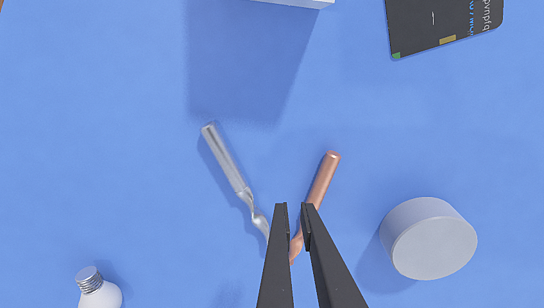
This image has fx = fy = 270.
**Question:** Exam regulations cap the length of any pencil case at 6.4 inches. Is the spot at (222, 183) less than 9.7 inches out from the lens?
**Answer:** yes

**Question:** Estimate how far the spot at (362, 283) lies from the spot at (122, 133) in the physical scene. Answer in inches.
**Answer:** Just about 8 inches.

